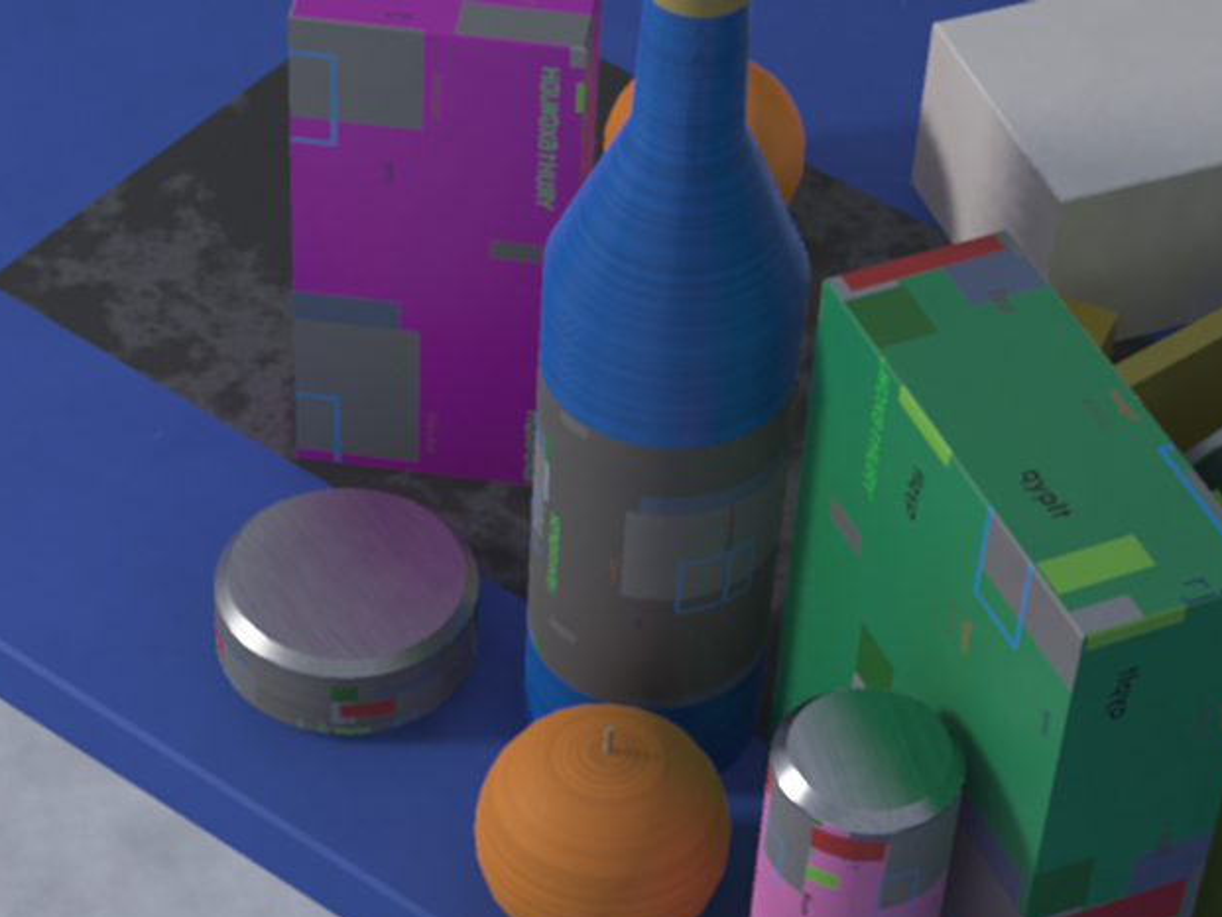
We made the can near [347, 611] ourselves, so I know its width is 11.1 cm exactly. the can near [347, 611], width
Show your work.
Real size ≈ 11.1 cm (given)
No estimate is needed, so the answer is 11.1 cm.
